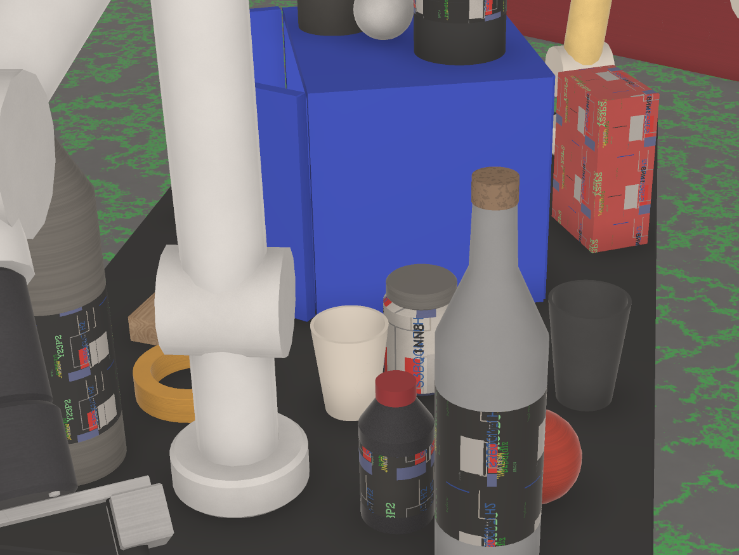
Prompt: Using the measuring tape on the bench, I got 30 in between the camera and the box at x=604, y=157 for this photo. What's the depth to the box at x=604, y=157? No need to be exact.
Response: 30 in

